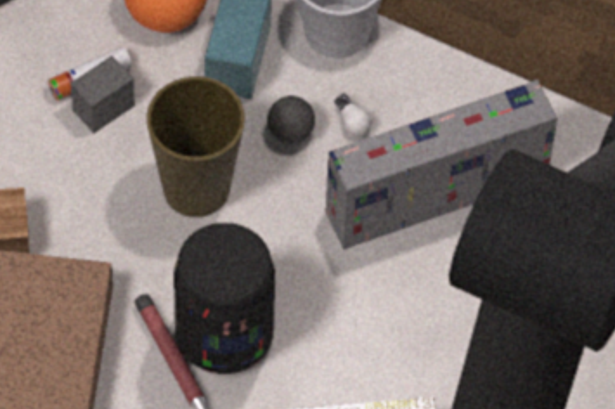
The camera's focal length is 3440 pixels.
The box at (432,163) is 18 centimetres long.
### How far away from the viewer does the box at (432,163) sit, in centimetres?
254 centimetres

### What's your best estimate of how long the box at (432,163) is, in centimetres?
18 centimetres

